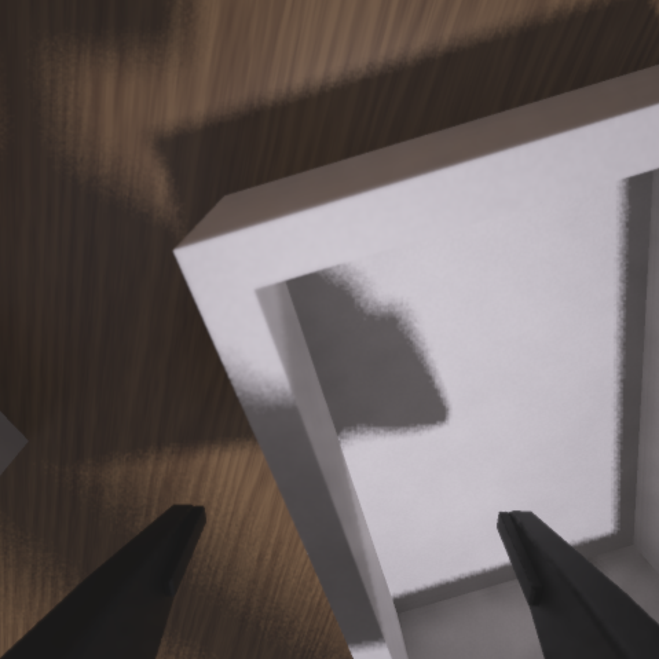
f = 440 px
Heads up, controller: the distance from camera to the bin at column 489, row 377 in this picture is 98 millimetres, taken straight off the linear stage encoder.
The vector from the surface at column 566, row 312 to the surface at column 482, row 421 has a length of 30 millimetres.
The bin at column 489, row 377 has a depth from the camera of 98 millimetres.
